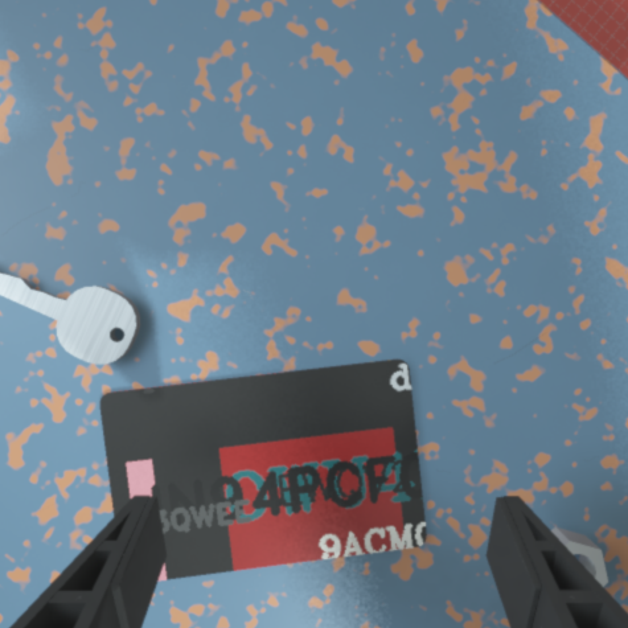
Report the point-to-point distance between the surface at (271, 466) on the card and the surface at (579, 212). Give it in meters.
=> Around 0.113 meters.
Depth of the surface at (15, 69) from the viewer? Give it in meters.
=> Around 0.137 meters.
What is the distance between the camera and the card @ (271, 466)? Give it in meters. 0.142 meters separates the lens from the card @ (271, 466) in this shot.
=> 0.142 meters.
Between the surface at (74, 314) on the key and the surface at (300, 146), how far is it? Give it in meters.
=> Around 0.076 meters.
